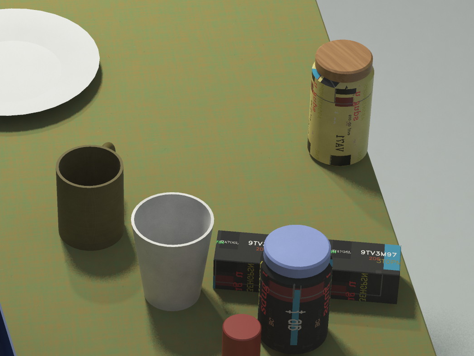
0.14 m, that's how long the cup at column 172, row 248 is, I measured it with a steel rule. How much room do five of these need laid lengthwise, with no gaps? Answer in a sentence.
That comes to 0.7 m.
